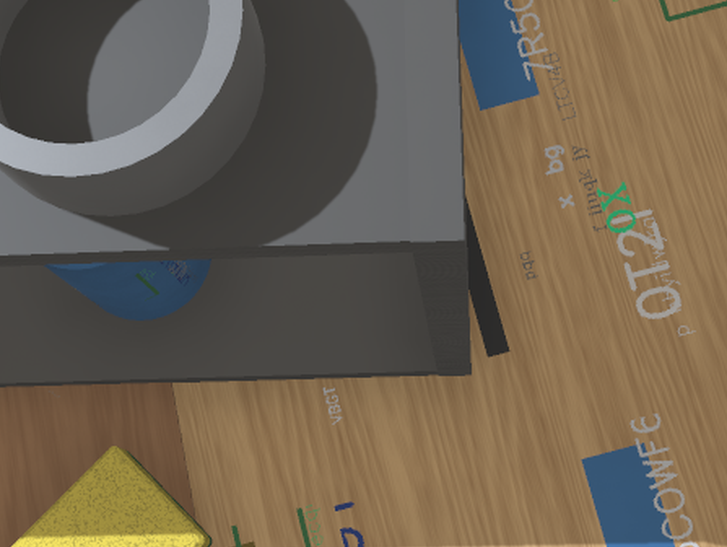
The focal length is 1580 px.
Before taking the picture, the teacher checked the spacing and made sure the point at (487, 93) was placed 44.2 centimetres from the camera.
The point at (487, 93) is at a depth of 44.2 centimetres.
